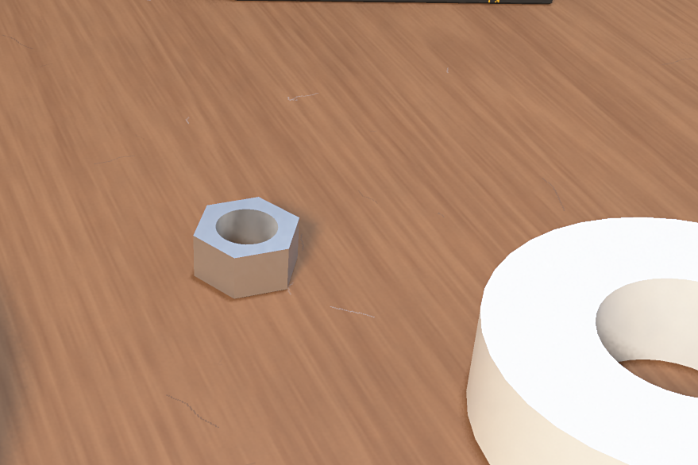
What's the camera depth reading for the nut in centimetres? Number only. 23.4
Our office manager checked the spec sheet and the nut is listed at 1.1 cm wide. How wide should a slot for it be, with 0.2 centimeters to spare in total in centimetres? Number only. 1.3
